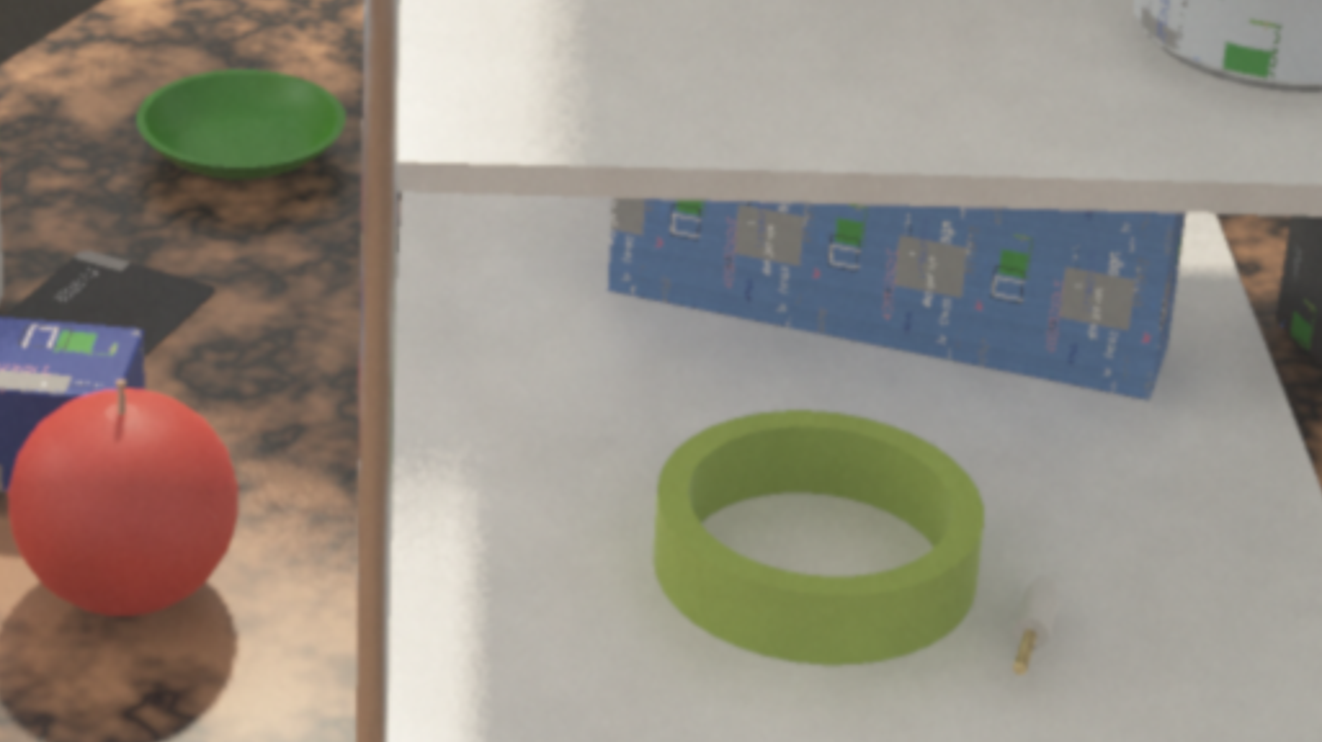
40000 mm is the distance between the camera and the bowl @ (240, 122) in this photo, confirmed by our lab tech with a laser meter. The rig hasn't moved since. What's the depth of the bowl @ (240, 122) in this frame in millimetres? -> It looks closer to 1245 mm, so I'd double-check that 40000 mm.
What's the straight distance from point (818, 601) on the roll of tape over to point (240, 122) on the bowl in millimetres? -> 372 mm
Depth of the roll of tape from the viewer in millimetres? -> 940 mm
